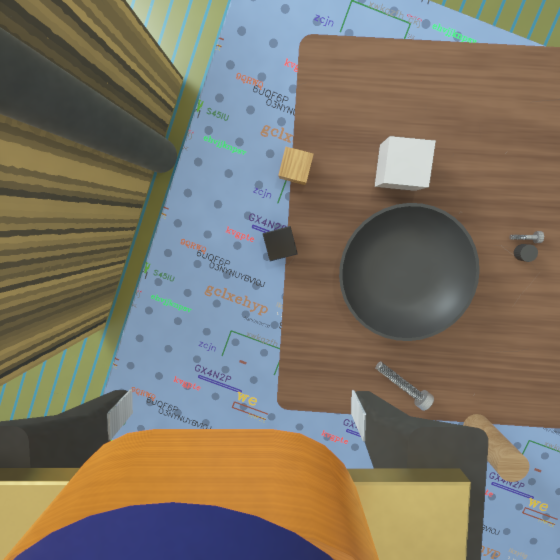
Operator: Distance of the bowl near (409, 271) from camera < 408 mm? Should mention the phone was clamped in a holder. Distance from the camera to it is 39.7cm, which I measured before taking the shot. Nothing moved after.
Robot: yes
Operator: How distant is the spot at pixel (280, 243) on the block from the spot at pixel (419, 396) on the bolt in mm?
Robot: 205 mm
